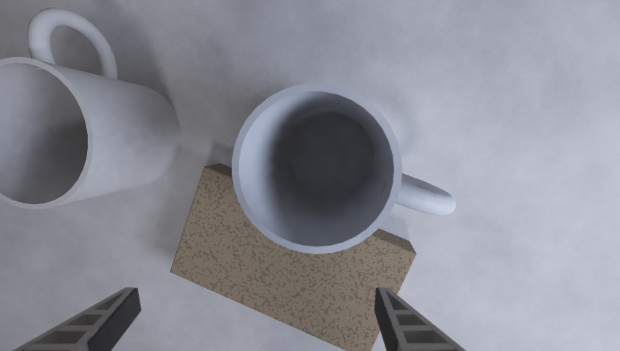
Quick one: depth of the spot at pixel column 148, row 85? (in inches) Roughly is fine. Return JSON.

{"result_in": 10}

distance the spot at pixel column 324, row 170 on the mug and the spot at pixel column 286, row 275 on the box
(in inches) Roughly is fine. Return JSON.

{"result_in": 3}

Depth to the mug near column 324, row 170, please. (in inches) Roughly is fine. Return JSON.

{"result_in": 9}

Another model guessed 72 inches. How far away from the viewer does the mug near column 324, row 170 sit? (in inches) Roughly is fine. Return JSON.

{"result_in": 9}

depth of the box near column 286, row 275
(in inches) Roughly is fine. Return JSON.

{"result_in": 9}

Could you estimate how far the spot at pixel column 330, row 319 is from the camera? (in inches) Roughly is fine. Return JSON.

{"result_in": 9}

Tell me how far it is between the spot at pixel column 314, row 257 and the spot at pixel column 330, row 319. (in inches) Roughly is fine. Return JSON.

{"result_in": 2}

